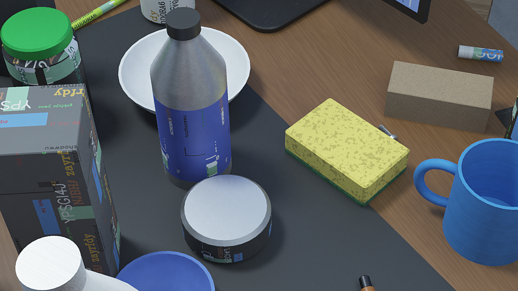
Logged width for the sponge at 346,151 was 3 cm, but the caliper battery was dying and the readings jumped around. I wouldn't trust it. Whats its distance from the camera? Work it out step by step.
Real size ≈ 7.5 cm
Edge pixels: (324, 180), (366, 121)
Size in the image = √((366 − 324)² + (180 − 121)²) = 72 px
Focal length ≈ 790 px
Distance from the camera = focal length × real size / size in the image = 790 × 7.5 / 72 = 82.3 cm
